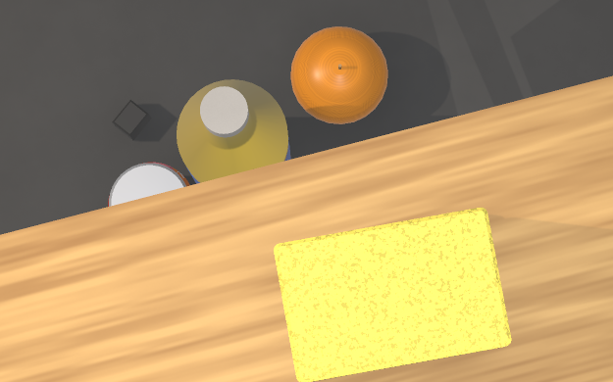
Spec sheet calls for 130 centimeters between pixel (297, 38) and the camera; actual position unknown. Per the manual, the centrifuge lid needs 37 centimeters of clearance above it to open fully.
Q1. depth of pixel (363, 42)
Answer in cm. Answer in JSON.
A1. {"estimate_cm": 147.1}

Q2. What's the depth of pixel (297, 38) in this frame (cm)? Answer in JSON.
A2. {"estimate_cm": 153.1}

